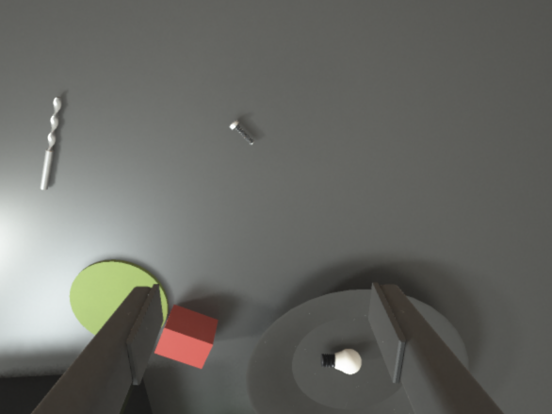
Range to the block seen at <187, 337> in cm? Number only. 31.7
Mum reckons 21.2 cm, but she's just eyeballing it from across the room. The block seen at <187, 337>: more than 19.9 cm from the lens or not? Yes.
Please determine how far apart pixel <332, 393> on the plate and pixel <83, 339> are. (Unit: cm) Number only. 24.5
